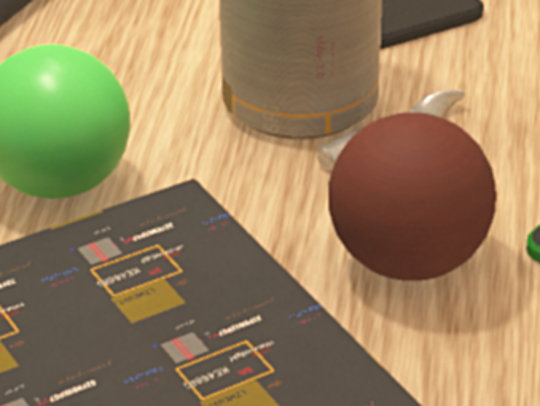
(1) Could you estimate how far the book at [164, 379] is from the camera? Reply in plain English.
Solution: It's roughly 27 in from the lens.
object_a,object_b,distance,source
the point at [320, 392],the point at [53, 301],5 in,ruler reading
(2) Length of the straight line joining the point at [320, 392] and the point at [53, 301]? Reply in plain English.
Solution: It comes to 5 in.
